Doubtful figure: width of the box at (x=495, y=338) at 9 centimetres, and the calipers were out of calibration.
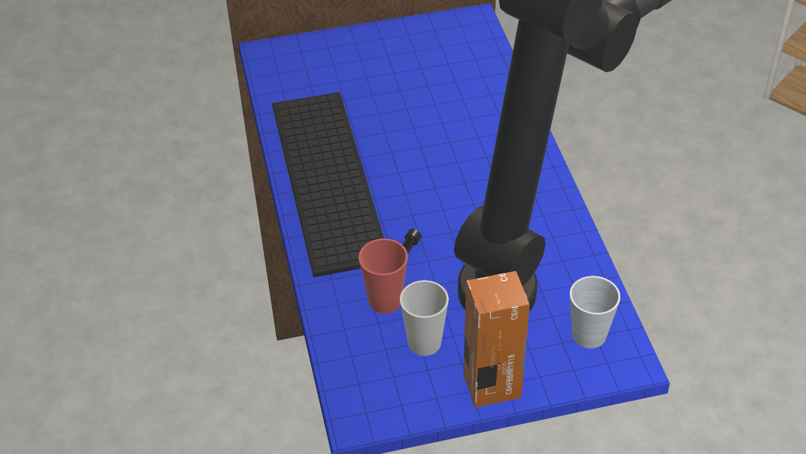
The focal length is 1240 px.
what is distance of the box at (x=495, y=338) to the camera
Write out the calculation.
Actual size ≈ 9.0 cm
Endpoints: (465, 338), (526, 340)
Apparent size = √((526 - 465)² + (340 - 338)²) = 61 px
Depth = focal length · actual size / apparent size = 1240 · 9.0 / 61 = 183.0 cm
